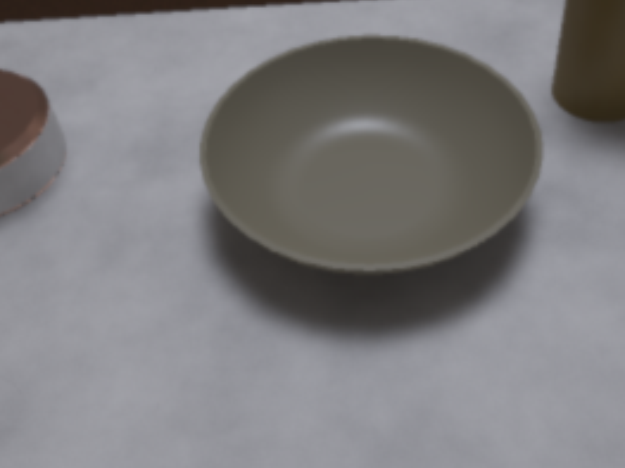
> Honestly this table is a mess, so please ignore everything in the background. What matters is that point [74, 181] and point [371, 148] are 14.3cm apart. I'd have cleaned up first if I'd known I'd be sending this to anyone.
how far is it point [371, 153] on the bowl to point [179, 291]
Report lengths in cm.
11.2cm
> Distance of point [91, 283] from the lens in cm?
29.7cm
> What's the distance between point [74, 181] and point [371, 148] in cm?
14.3cm
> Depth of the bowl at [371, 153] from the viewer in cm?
33.4cm
